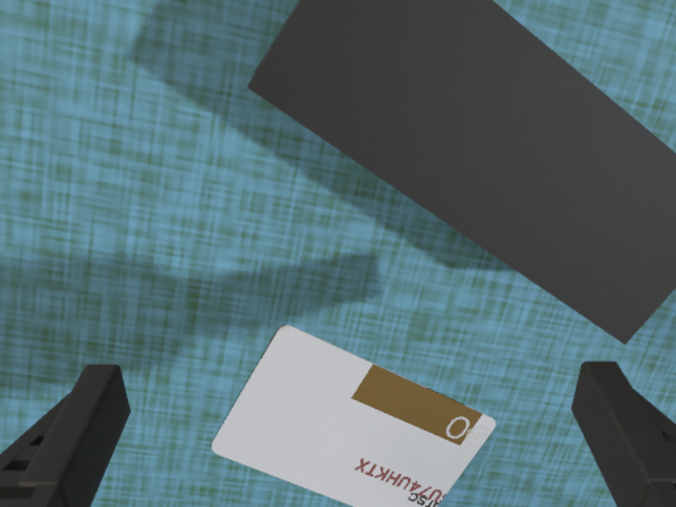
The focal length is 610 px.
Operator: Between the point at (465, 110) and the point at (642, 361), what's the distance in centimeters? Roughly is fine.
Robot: ~14 cm
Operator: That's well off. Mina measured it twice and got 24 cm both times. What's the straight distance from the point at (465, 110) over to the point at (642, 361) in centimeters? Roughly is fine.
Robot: The answer is 24 cm.
